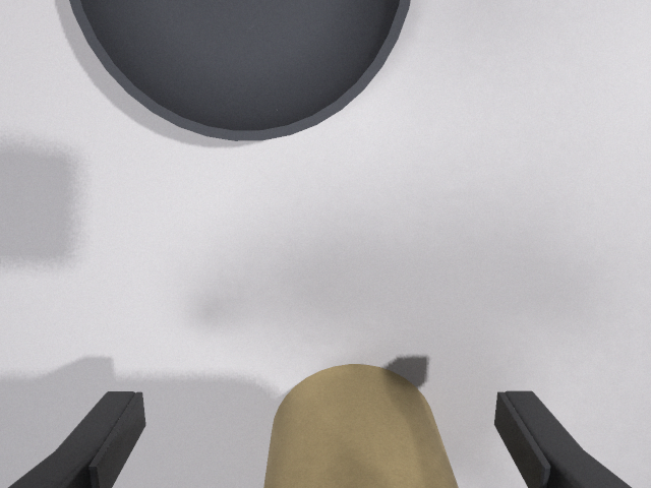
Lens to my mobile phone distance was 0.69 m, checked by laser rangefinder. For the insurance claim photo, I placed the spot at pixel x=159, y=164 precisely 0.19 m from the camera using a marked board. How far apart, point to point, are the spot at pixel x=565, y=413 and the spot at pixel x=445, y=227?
0.102 m.
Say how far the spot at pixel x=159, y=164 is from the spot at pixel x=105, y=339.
0.077 m.
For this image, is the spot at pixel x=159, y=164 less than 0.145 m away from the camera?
No.
